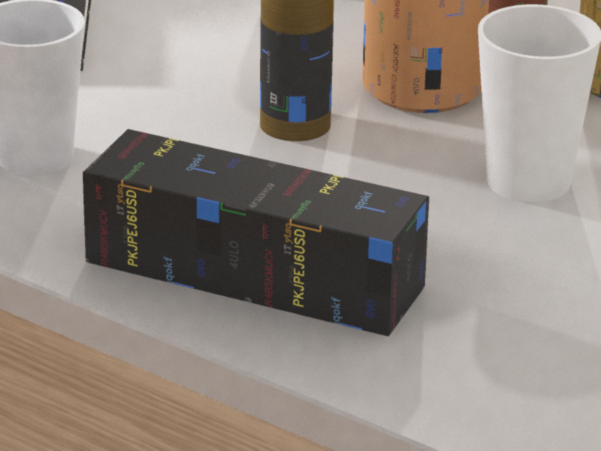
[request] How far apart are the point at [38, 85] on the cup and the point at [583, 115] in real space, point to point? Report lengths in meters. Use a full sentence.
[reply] Measured in 3D, the distance from the point at [38, 85] on the cup to the point at [583, 115] is 0.35 m.
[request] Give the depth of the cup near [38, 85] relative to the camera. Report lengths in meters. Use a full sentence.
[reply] The camera depth at the cup near [38, 85] is 1.54 m.
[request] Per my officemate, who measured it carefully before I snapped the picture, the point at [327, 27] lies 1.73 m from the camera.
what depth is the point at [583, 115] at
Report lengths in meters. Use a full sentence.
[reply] The distance between the lens and the point at [583, 115] is 1.67 m.
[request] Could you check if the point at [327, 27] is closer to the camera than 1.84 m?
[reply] Yes
